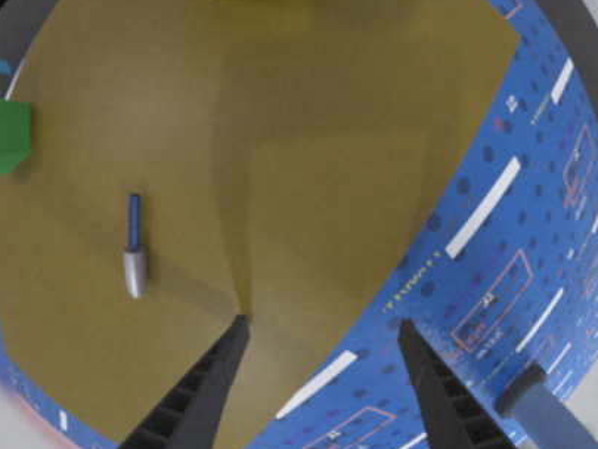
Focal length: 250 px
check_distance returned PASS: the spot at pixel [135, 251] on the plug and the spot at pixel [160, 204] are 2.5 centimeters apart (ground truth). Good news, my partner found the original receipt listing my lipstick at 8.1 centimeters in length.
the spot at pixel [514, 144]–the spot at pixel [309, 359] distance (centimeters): 18
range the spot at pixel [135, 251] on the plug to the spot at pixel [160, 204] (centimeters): 2.5
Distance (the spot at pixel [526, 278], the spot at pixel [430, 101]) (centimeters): 14.8
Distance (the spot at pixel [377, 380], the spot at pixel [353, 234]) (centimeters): 10.2
